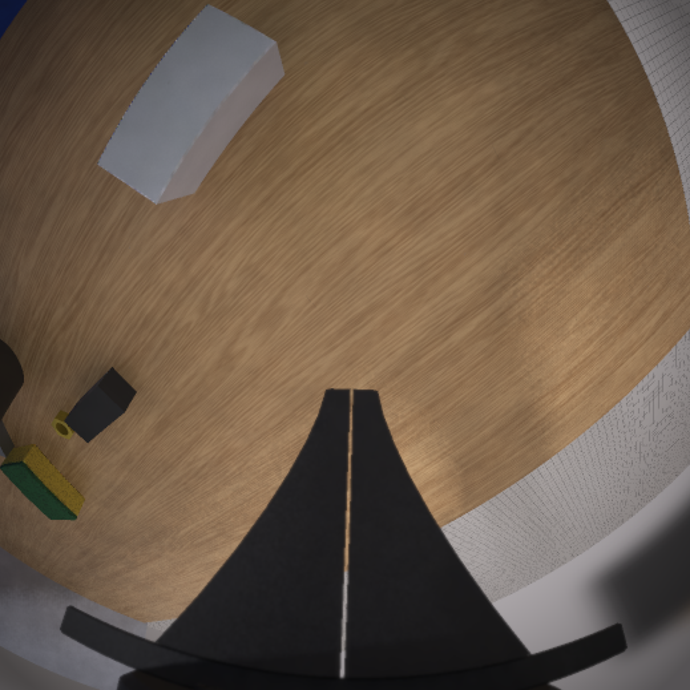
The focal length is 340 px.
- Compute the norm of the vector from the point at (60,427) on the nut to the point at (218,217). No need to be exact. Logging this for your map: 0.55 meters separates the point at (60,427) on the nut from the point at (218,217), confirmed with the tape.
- 0.55 meters
